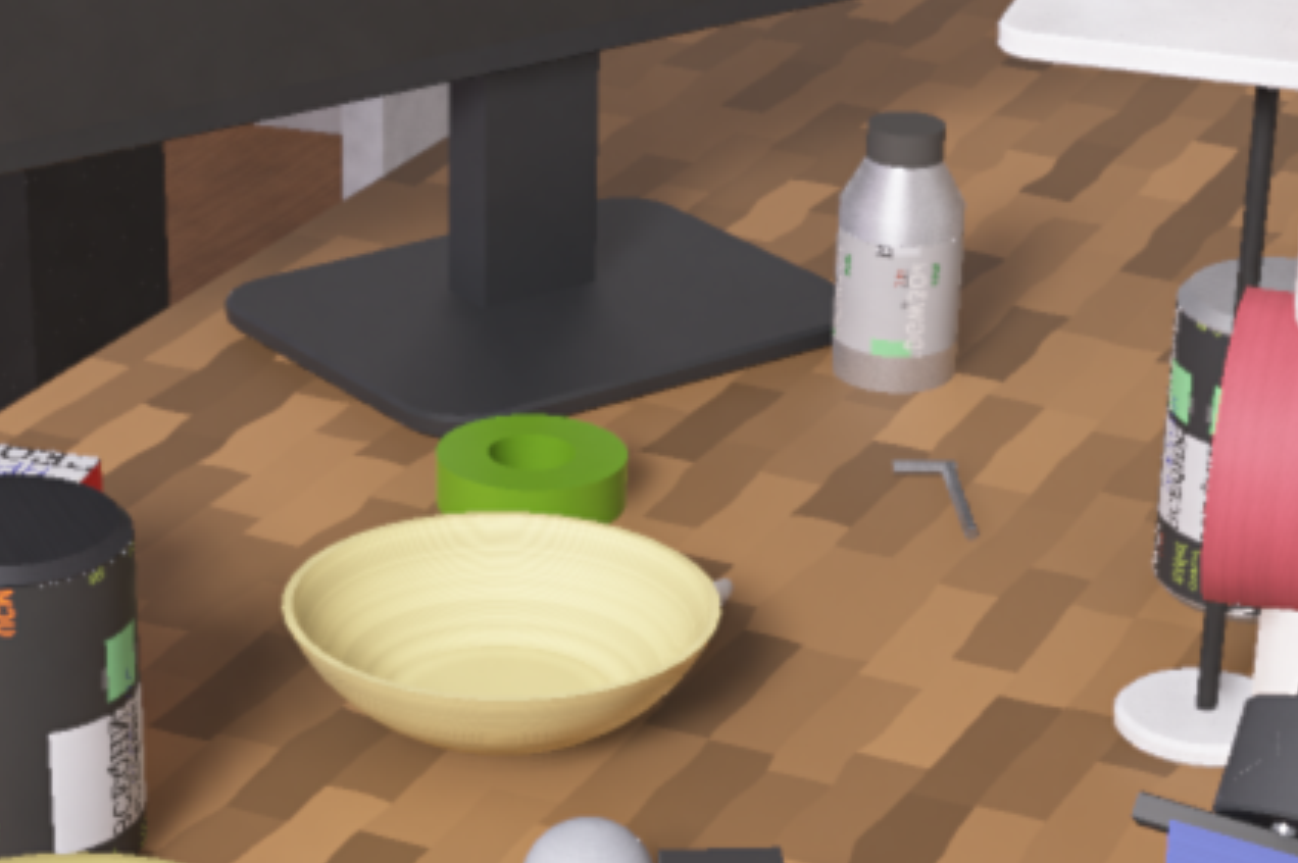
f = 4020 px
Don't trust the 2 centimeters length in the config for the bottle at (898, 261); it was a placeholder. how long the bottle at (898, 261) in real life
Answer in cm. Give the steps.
Distance ≈ 154.6 cm
Endpoints: (893, 391), (906, 113)
Apparent size = √((906 - 893)² + (391 - 113)²) = 278 px
Actual size = distance × apparent size / focal length = 154.6 × 278 / 4020 = 10.7 cm
